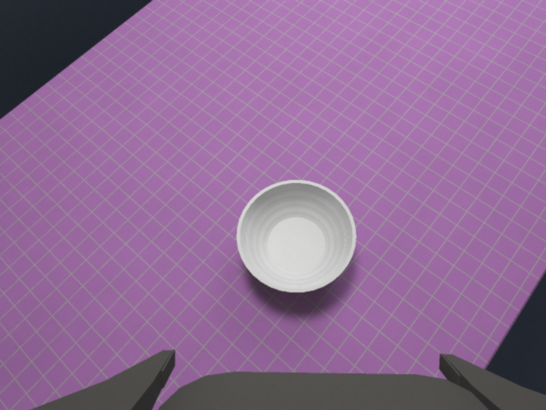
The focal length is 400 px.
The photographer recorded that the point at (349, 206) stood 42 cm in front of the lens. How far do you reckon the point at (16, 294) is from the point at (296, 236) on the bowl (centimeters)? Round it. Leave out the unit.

29

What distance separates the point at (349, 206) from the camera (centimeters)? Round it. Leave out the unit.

42

